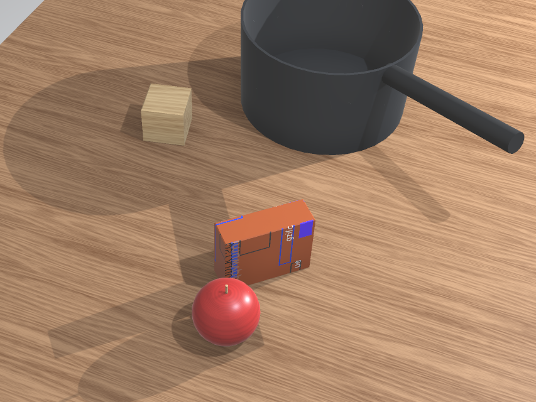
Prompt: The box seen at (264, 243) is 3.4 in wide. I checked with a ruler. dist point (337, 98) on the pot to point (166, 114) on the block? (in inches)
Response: 6.5 in

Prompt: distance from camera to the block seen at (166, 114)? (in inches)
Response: 32.3 in.

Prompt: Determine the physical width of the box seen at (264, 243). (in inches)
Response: 3.4 in wide.

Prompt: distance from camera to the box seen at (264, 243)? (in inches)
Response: The depth is 27.5 in.

